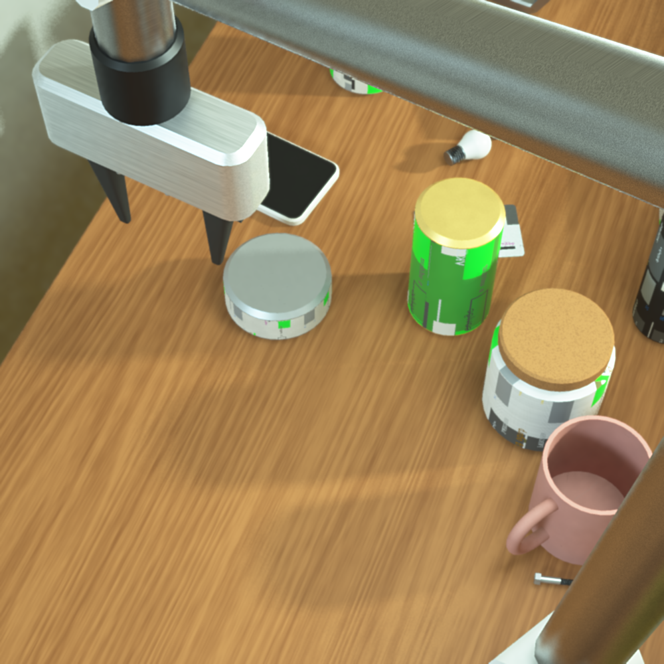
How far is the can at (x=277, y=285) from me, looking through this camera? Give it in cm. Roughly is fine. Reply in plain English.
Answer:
Roughly 107 cm from the viewpoint.
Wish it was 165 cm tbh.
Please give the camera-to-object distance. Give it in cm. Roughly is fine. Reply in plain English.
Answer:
Estimated at 107 cm.
